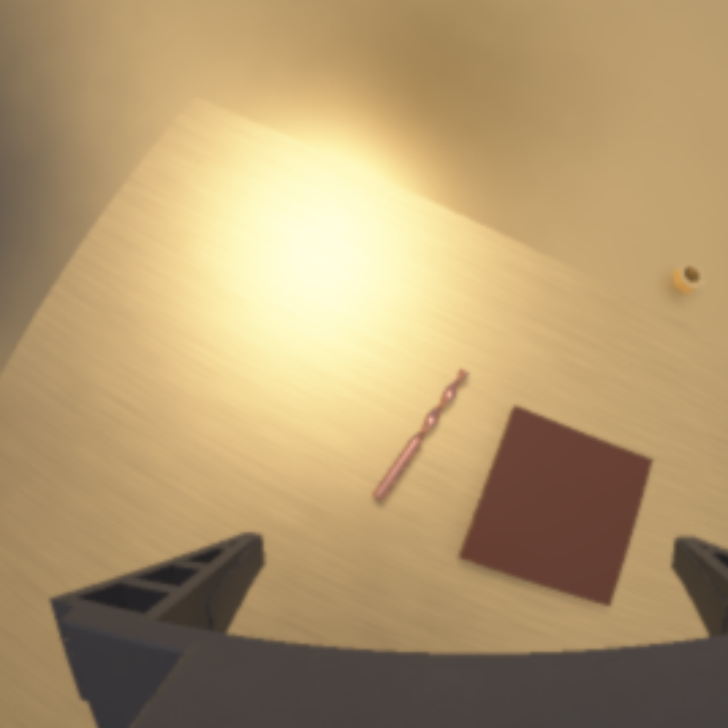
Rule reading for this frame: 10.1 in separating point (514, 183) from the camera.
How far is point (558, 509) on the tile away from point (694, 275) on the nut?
Approx. 5.1 in.
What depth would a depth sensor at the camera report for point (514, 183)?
10.1 in.
